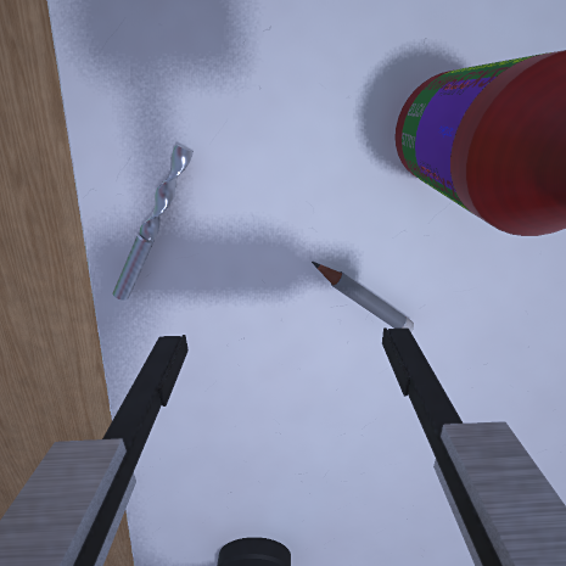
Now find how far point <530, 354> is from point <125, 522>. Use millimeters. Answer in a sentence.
The segment joining point <125, 522> and point <530, 354> has a length of 2183 mm.
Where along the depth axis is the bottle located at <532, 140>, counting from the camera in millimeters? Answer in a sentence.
Relative to the camera, the bottle located at <532, 140> sits at a depth of 99 mm.
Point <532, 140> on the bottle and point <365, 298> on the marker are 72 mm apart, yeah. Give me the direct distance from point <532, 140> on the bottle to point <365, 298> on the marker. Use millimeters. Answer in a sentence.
Taking depth into account, point <532, 140> on the bottle and point <365, 298> on the marker are 72 mm apart.
